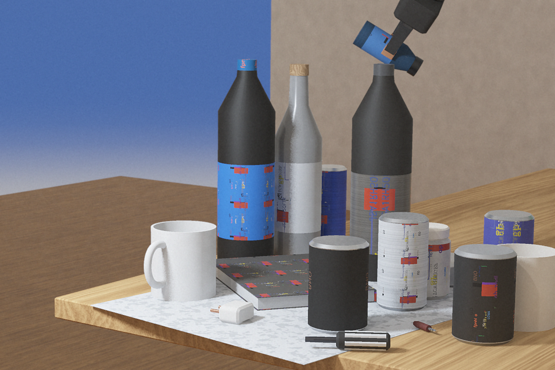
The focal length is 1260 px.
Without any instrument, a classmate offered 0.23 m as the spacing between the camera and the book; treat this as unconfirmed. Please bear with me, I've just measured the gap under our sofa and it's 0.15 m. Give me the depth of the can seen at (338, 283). 1.52 m
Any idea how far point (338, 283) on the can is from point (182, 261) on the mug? 0.26 m
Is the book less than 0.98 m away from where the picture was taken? No
